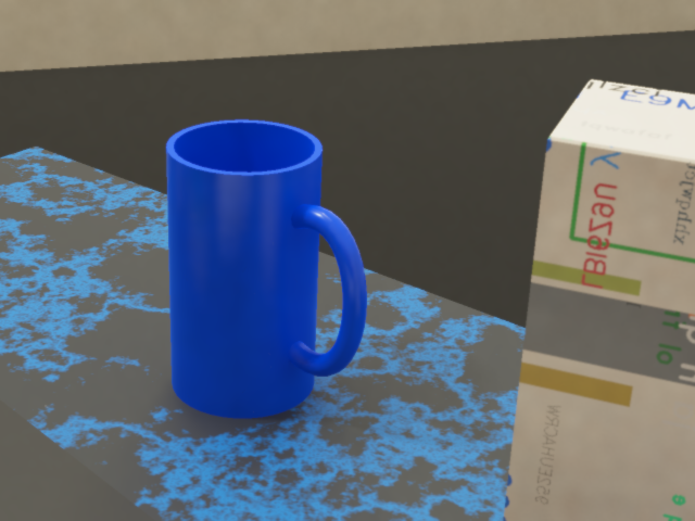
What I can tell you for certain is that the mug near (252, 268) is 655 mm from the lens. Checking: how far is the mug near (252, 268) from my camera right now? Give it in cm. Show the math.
Depth = 65.5 cm (your figure)
There's nothing to calculate: the depth is 65.5 cm.
